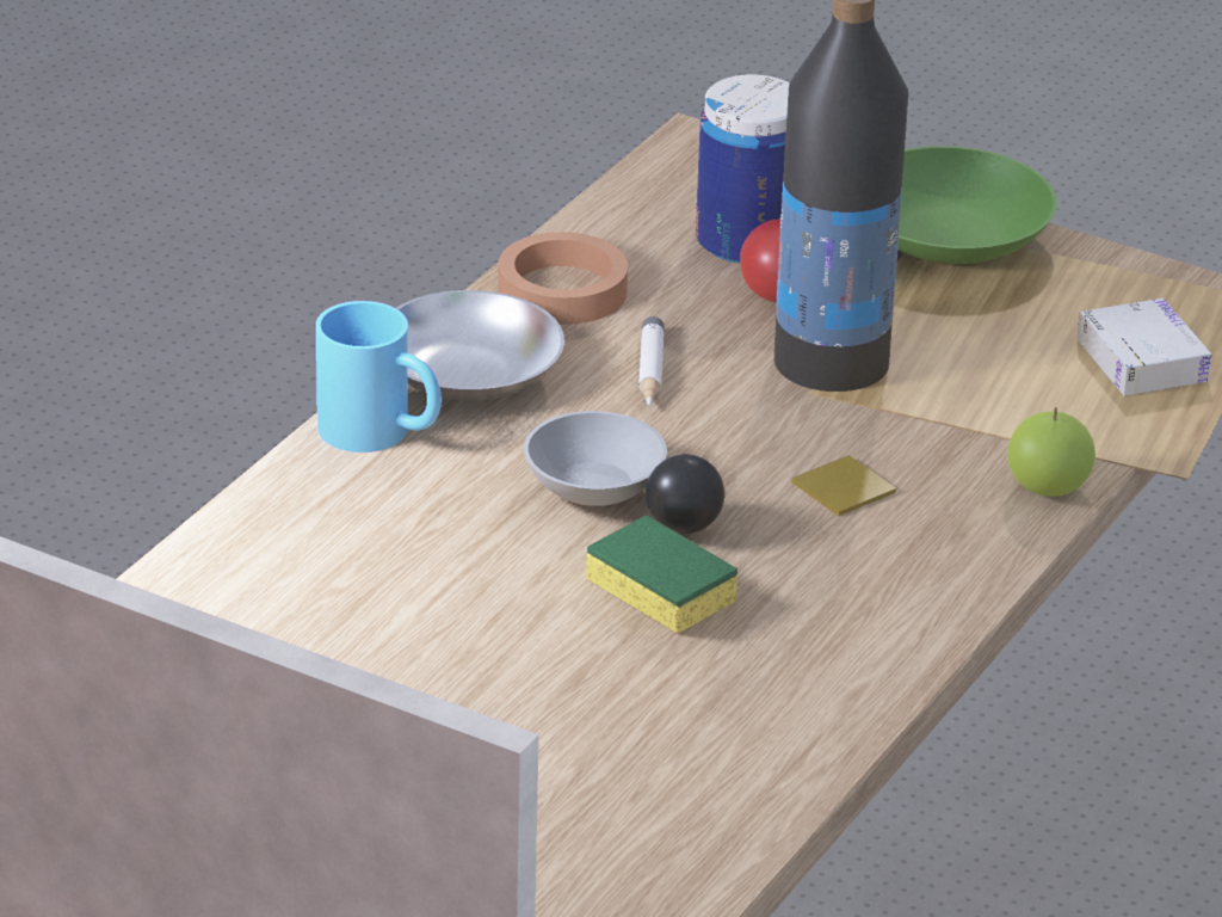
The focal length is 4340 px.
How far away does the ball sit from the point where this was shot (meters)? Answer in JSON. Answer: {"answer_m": 3.1}
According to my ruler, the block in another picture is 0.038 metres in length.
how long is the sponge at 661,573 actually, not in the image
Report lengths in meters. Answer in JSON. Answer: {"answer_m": 0.1}
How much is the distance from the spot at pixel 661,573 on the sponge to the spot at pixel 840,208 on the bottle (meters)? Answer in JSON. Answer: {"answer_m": 0.3}
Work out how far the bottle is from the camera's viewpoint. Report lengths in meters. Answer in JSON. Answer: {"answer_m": 3.2}
